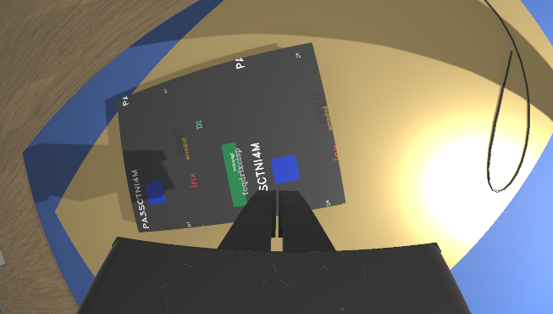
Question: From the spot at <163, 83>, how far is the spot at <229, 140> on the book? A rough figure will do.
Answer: 9 cm

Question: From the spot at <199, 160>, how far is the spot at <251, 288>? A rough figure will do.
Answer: 17 cm

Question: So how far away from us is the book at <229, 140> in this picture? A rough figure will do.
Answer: 21 cm

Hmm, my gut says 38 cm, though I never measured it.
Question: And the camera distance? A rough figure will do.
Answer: 21 cm

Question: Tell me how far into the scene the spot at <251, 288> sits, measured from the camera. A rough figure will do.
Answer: 6 cm

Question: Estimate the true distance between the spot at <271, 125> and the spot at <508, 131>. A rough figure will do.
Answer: 26 cm

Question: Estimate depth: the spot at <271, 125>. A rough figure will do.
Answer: 21 cm

